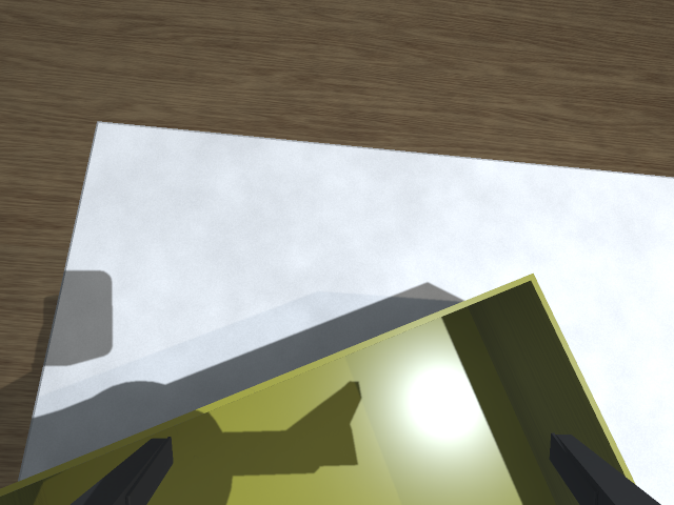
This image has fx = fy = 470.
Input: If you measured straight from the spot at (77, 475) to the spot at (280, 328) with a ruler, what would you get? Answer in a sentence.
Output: Measured point to point, the spot at (77, 475) and the spot at (280, 328) are 4 inches apart.
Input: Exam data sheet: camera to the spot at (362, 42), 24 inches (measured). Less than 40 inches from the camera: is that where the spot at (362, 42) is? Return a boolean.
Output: True
